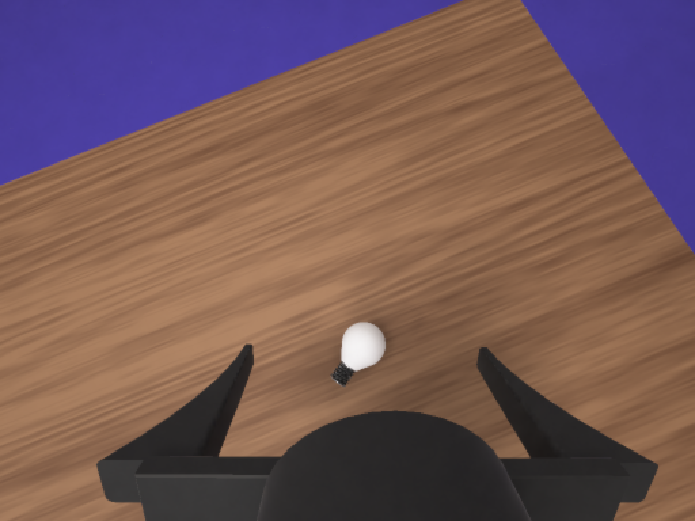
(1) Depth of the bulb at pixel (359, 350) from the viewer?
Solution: about 0.2 m
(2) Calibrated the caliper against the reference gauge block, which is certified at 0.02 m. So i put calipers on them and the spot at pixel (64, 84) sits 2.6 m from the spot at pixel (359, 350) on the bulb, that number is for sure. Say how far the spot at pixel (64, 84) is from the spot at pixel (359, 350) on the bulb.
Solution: 2.6 m
